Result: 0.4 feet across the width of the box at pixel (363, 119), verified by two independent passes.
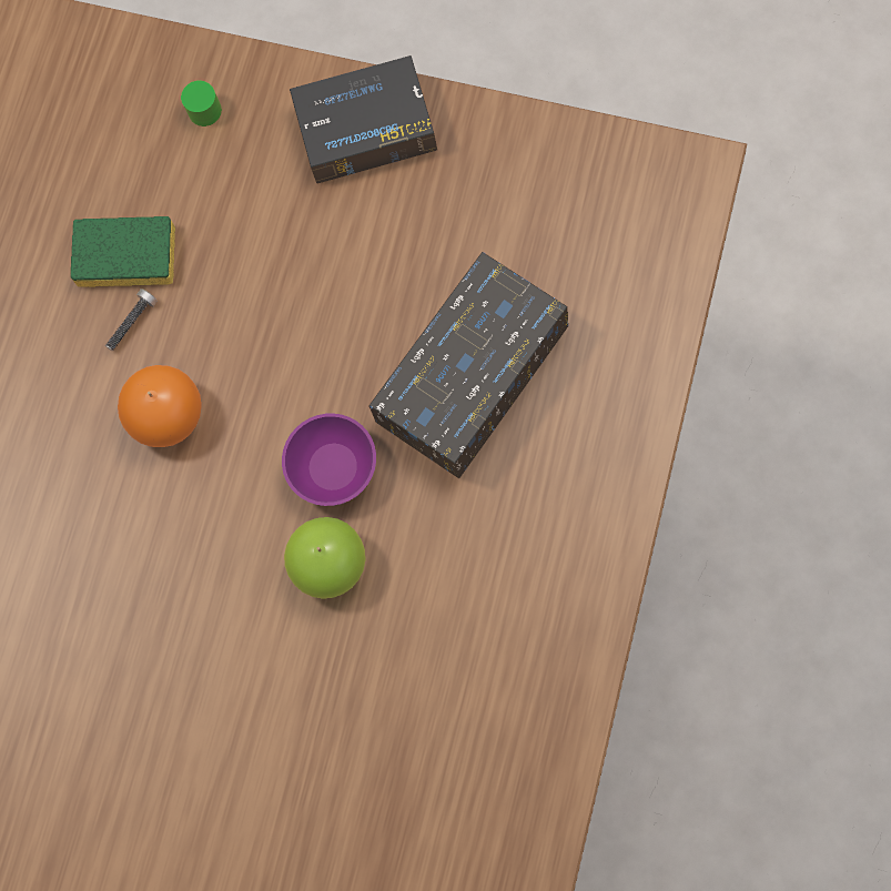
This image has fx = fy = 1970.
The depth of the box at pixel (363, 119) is 6.3 feet.
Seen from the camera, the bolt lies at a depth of 6.2 feet.
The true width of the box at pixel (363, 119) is 0.4 feet.
